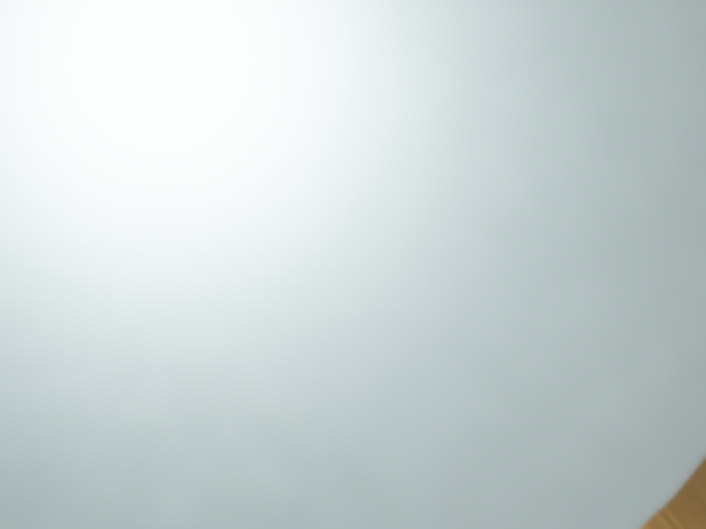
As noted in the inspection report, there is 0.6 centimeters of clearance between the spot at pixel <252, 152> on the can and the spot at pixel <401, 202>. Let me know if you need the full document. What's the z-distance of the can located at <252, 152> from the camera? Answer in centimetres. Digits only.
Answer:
2.8
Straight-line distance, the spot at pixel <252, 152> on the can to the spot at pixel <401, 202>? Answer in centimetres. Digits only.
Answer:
0.6
